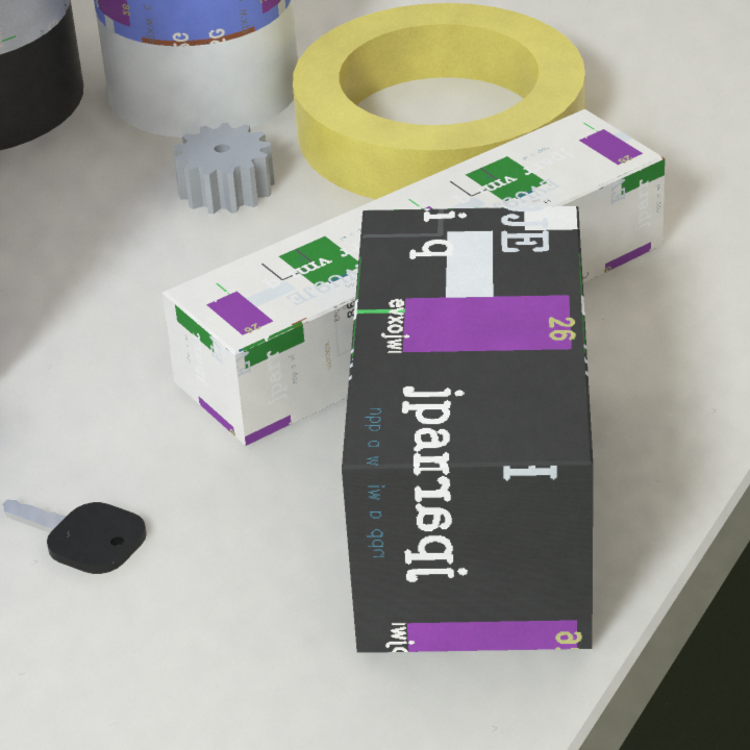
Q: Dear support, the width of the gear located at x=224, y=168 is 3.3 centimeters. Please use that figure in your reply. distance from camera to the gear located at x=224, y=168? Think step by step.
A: Physical span ≈ 3.3 cm (given)
Edge pixels: (176, 173), (271, 163)
Span in pixels = √((271 - 176)² + (173 - 163)²) = 96 px
Focal length ≈ 2240 px
Depth = focal length × physical span / span in pixels = 2240 × 3.3 / 96 = 77.0 cm
